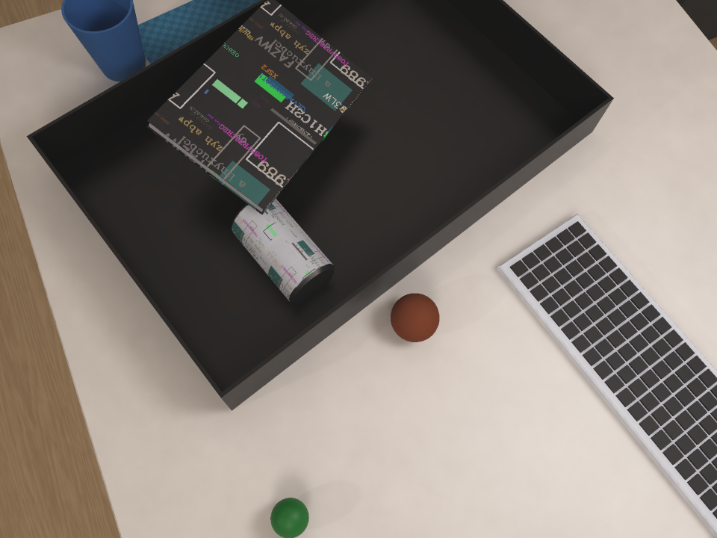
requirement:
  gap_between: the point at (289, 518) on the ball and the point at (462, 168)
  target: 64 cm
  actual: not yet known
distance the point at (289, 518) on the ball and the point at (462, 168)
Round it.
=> Around 48 cm, point to point.
